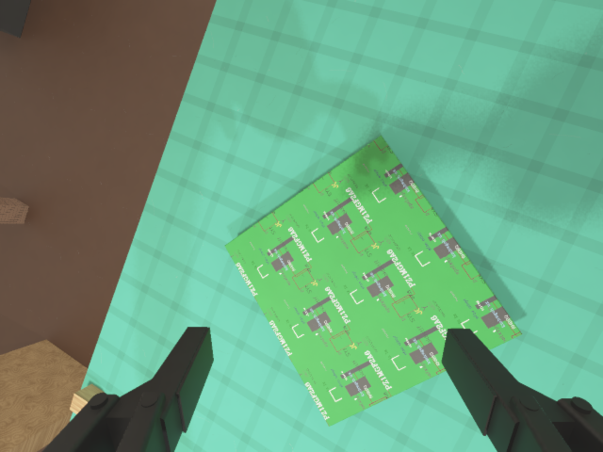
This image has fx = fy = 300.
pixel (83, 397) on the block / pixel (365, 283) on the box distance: 35 centimeters
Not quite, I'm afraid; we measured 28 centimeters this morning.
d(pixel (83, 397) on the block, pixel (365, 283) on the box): 28 centimeters
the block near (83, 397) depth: 28 centimeters
